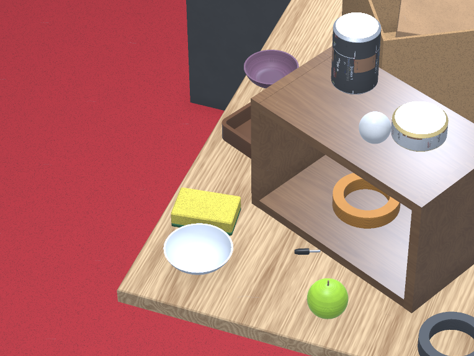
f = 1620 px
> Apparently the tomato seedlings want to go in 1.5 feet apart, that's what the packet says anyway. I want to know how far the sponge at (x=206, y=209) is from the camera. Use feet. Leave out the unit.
8.7
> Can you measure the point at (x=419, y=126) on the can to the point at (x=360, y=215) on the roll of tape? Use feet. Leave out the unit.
0.8
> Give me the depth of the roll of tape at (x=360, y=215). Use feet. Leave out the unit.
8.6
